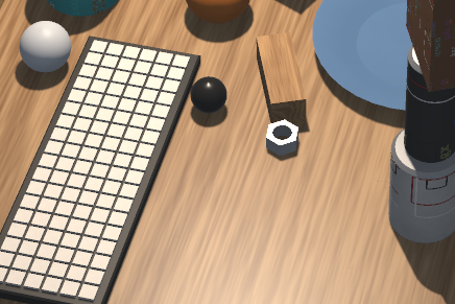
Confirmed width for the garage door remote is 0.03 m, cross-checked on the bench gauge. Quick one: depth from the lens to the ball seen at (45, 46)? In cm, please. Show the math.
Physical size ~ 5.4 cm
Opposite edges: (20, 46), (70, 46)
Size in pixels = 70 - 20 = 50 px
Focal length ~ 2100 px
Depth = focal length * physical size / size in pixels = 2100 * 5.4 / 50 = 226.8 cm
